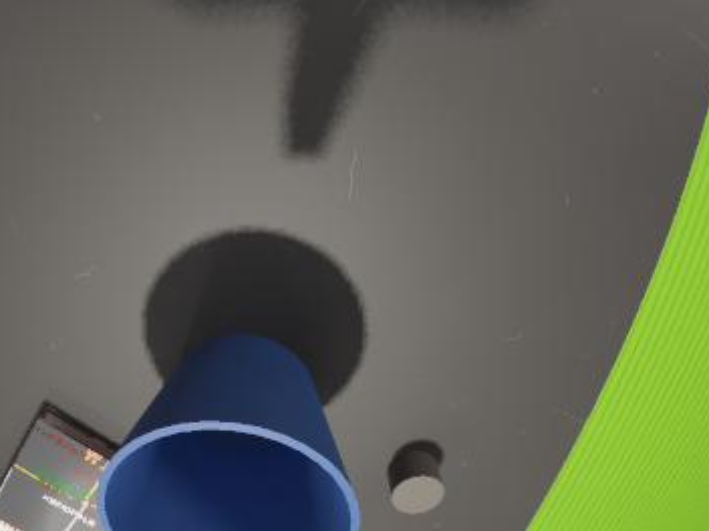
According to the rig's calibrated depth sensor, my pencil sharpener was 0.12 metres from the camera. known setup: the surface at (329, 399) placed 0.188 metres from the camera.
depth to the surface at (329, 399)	0.188 metres
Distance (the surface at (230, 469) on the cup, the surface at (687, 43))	0.208 metres
